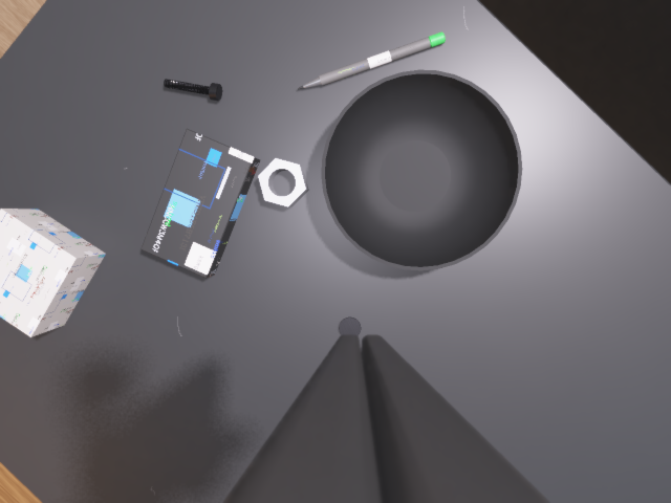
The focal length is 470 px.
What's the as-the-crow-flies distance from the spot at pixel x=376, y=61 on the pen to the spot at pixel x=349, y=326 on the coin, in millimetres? 241
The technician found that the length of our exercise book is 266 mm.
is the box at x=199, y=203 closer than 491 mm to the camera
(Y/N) Y.
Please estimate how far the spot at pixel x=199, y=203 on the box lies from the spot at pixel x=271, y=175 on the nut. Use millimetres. 69
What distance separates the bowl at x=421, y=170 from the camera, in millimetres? 422
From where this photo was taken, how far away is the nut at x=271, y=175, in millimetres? 420
